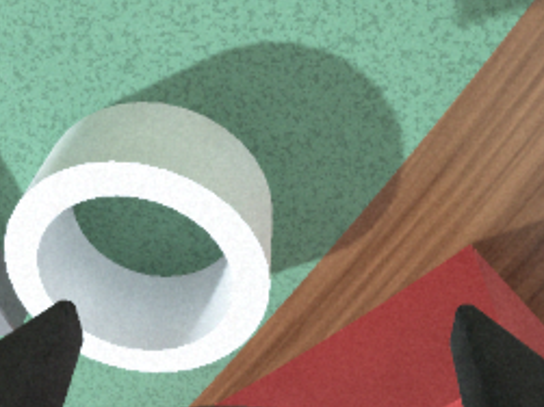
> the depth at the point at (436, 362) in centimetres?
I'd estimate 25 centimeters.
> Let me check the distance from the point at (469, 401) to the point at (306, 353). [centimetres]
It comes to 18.2 centimeters.
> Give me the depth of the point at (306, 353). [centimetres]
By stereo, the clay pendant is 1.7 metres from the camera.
The point at (306, 353) sits about 31.9 centimeters away.
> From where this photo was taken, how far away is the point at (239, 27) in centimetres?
Around 23 centimeters.
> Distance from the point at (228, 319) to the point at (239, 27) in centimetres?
Estimated: 11.1 centimeters.
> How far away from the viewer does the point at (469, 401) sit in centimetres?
I'd say 14.2 centimeters.
